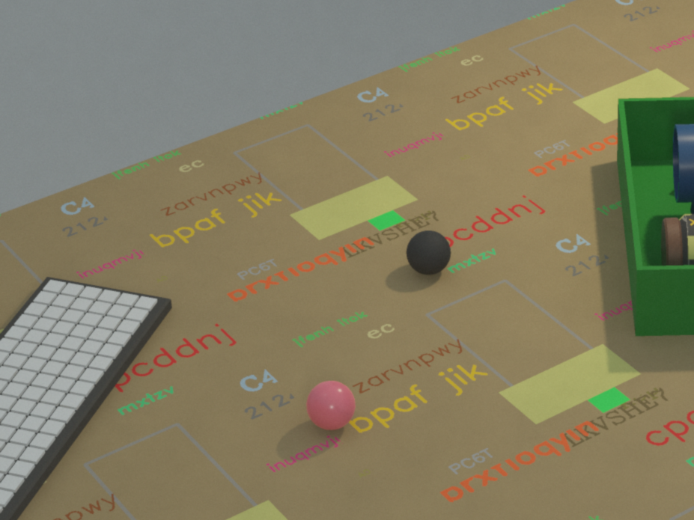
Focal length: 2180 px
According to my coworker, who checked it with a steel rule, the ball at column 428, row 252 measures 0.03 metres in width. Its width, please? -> 0.03 metres.
